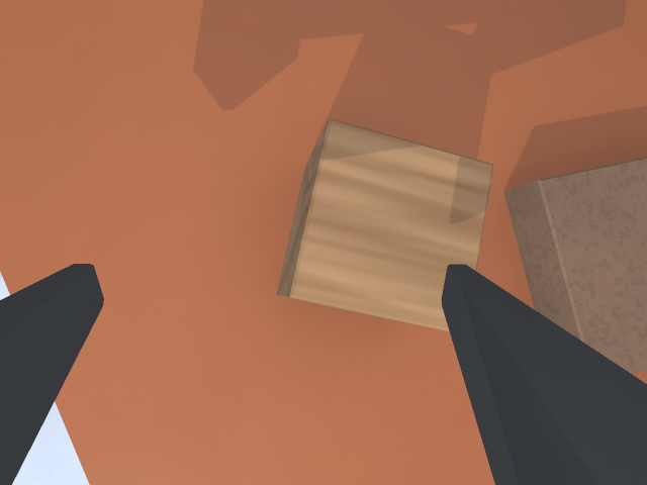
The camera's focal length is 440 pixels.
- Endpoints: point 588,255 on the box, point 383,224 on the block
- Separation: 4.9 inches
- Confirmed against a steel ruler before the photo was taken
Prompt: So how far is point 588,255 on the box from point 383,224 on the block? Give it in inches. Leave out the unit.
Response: 4.9

